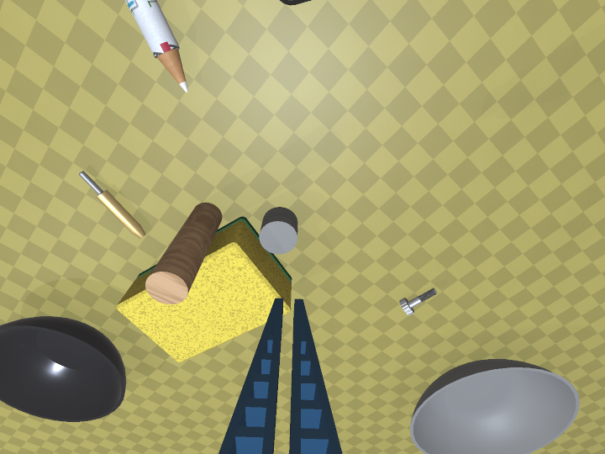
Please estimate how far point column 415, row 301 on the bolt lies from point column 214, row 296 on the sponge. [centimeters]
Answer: 16.1
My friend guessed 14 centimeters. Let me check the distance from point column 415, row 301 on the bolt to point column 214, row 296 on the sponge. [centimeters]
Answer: 16.1
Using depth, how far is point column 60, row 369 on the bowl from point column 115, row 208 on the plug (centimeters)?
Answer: 19.9
